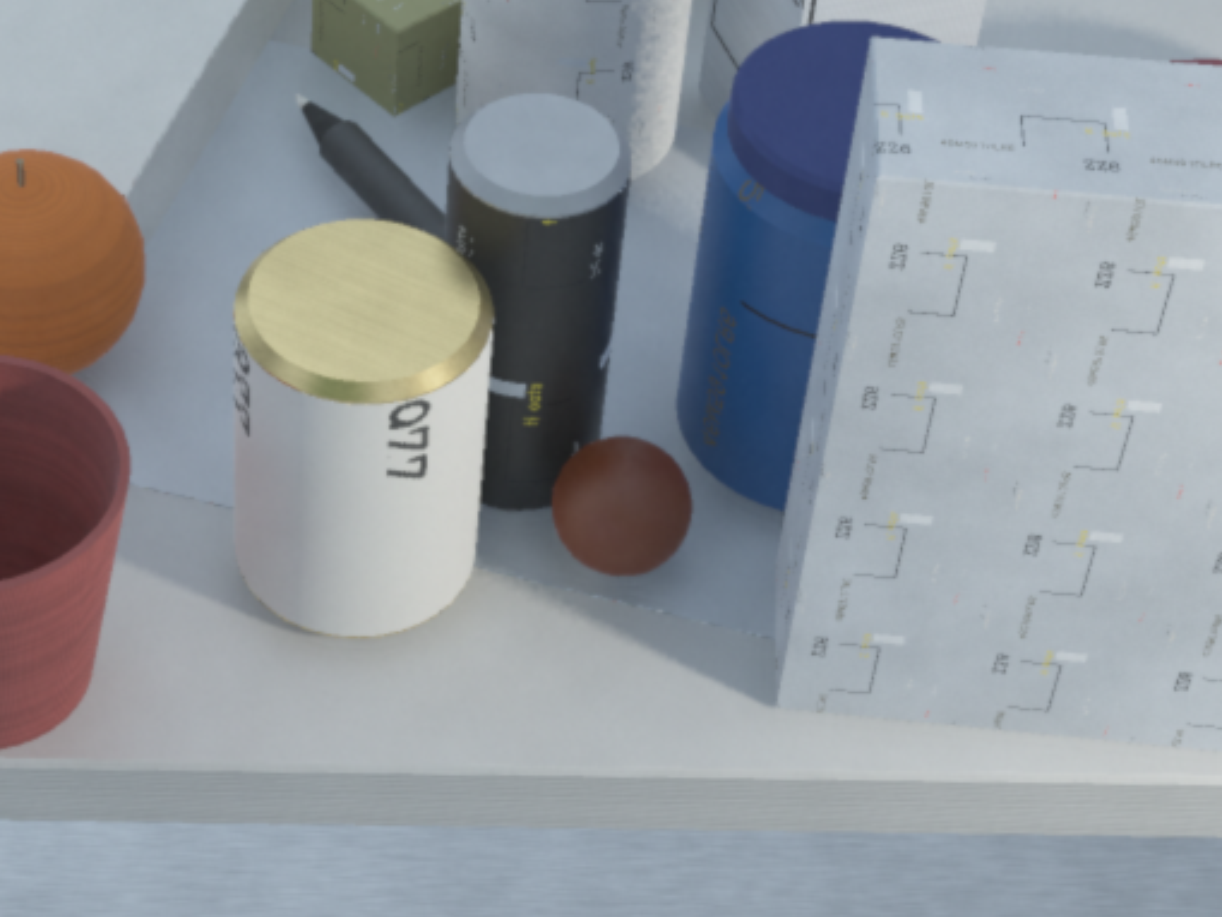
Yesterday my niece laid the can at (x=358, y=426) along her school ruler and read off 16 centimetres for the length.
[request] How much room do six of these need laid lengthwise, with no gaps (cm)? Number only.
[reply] 96
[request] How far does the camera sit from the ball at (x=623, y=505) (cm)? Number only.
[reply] 113
